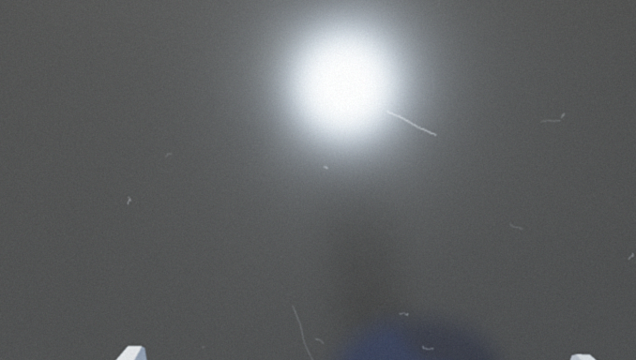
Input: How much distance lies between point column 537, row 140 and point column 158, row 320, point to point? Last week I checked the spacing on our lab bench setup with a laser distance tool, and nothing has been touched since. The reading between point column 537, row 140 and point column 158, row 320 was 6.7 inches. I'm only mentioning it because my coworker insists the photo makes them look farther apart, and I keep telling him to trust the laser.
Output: Taking depth into account, point column 537, row 140 and point column 158, row 320 are 6.7 inches apart.
